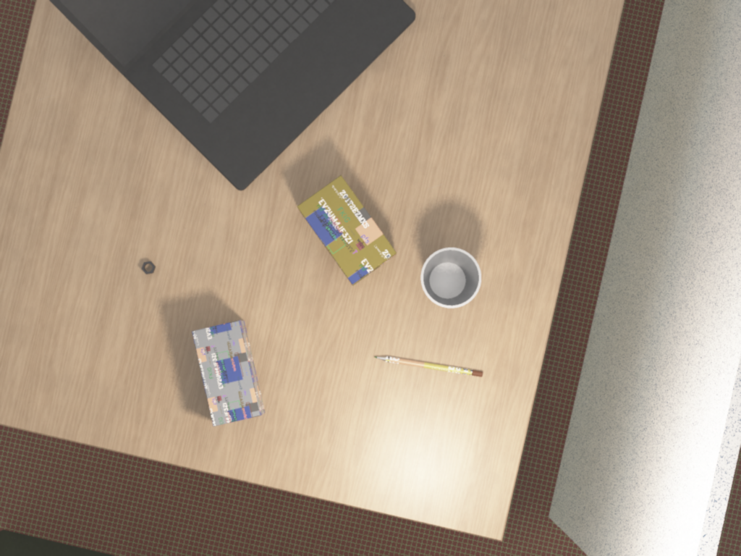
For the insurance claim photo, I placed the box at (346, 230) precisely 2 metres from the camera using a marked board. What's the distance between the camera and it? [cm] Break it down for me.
Depth ≈ 200.0 cm, as given
No estimate is needed, so the answer is 200.0 cm.
